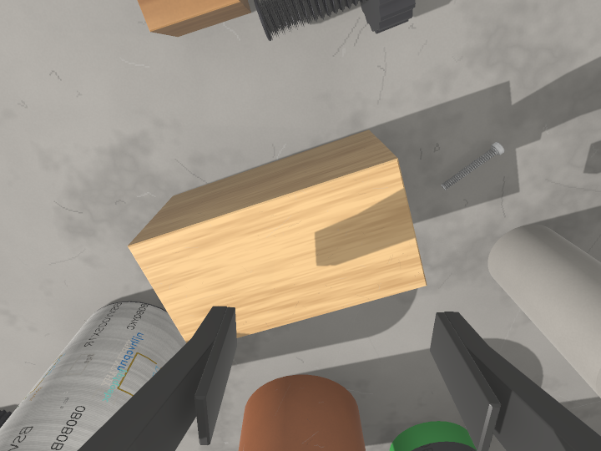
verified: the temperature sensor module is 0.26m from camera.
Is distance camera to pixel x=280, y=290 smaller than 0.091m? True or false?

false

